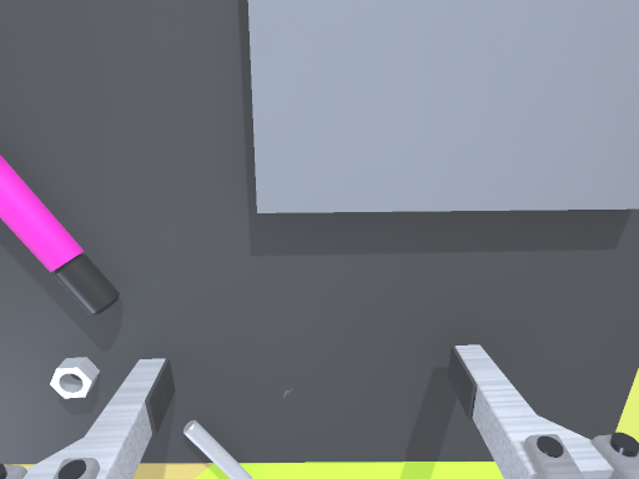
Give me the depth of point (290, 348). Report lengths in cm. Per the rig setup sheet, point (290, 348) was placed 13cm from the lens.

13

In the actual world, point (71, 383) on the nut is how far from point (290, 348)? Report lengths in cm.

7

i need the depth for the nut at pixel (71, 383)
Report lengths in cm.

12.6

